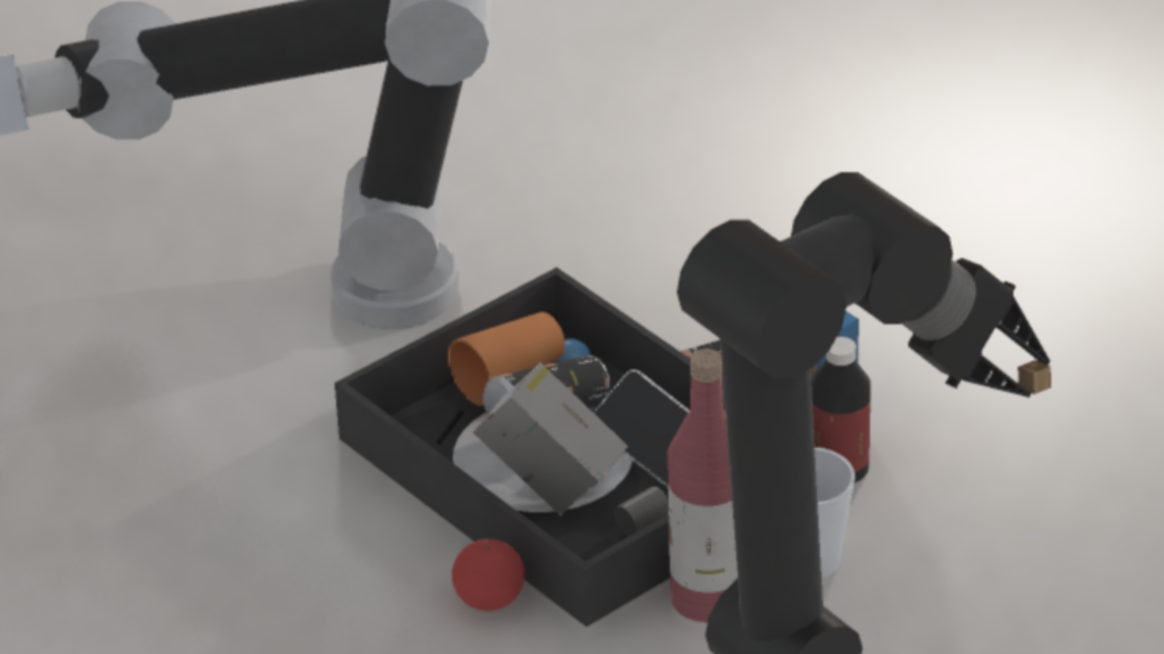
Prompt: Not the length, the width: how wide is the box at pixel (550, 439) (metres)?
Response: 0.13 metres.

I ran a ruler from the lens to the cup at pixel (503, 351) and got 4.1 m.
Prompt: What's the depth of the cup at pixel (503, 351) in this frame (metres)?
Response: 4.1 metres.

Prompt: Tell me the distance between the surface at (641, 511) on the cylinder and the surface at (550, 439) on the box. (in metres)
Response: 0.12 metres.

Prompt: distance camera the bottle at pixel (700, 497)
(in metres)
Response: 3.8 metres.

